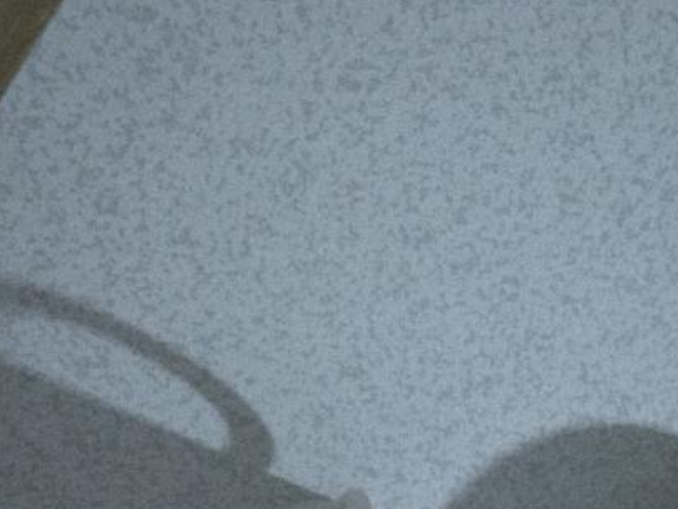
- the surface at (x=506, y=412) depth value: 24 centimeters
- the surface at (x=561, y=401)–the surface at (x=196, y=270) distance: 19 centimeters
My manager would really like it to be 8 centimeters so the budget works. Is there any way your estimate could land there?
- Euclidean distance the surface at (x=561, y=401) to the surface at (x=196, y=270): 19 centimeters
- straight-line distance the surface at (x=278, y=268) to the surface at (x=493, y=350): 11 centimeters
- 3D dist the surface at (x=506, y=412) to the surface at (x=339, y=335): 9 centimeters
